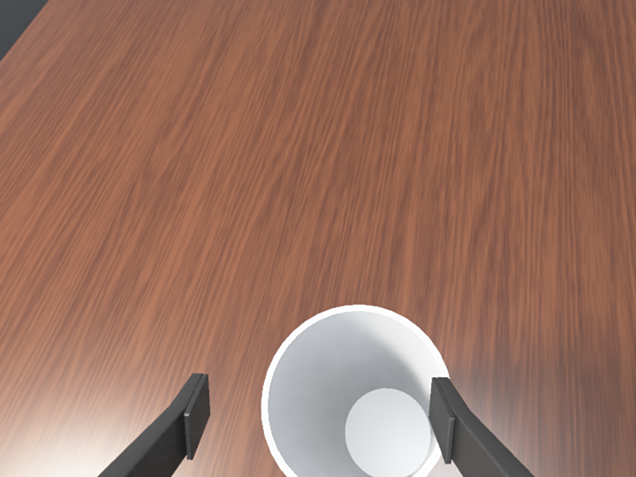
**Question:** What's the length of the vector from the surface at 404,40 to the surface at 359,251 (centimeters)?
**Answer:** 25.7

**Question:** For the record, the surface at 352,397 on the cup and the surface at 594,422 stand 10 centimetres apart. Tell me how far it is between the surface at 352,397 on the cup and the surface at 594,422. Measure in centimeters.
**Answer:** 10

